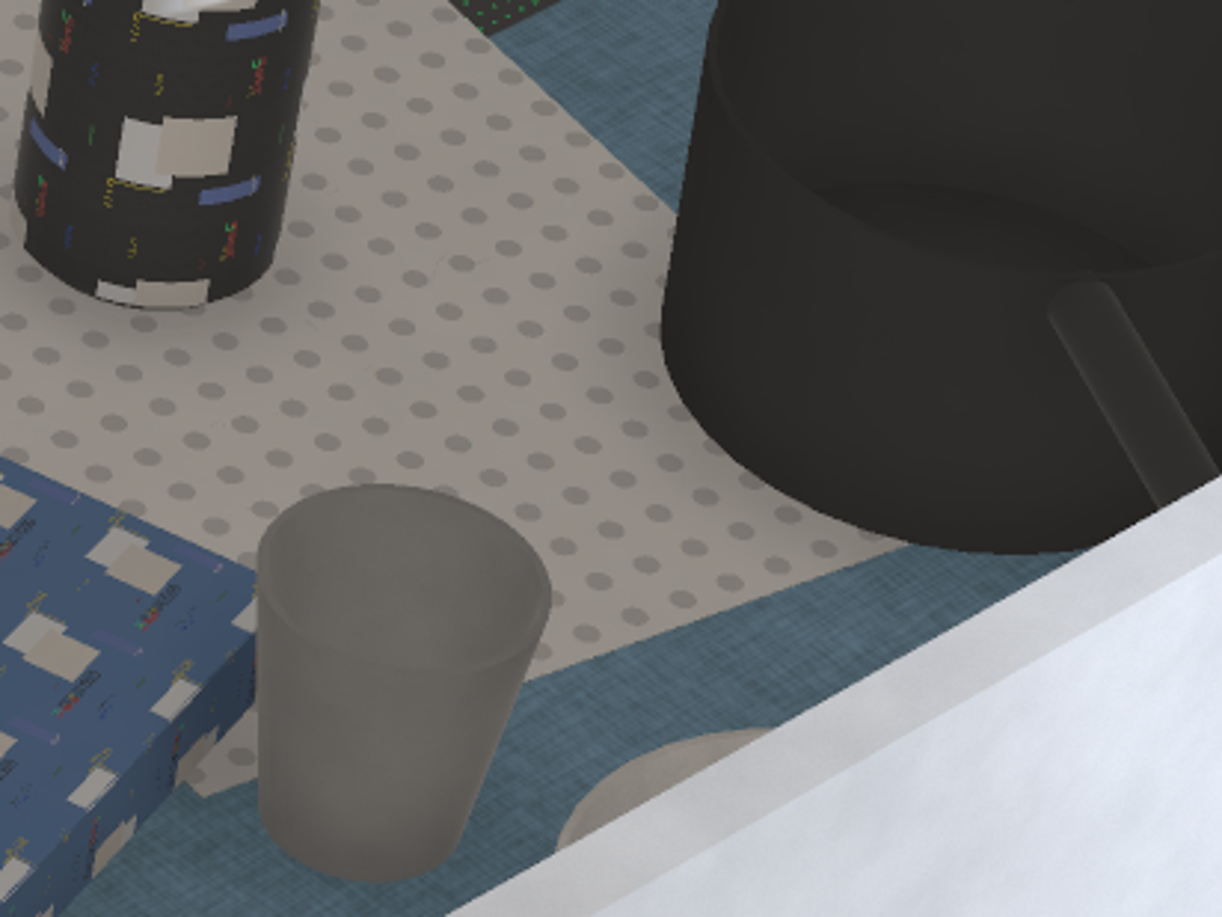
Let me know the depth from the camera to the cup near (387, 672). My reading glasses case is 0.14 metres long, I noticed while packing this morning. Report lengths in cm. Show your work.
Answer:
Real span ≈ 11.8 cm
Edge pixels: (403, 488), (403, 876)
Span in the image = 876 - 488 = 388 px
Focal length ≈ 10210 px
Depth = focal length × real span / span in the image = 10210 × 11.8 / 388 = 310.5 cm
